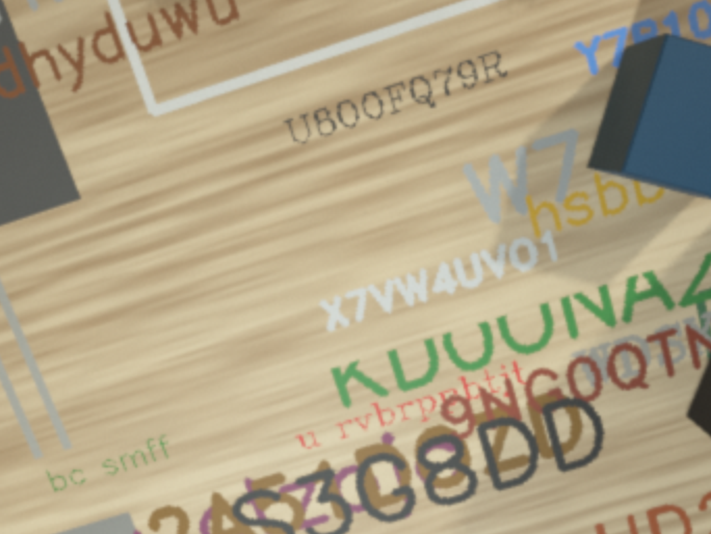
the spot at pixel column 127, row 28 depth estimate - 8.5 inches.
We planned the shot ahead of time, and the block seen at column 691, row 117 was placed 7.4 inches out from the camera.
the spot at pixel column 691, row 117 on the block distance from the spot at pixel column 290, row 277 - 4.1 inches.
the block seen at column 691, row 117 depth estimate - 7.4 inches.
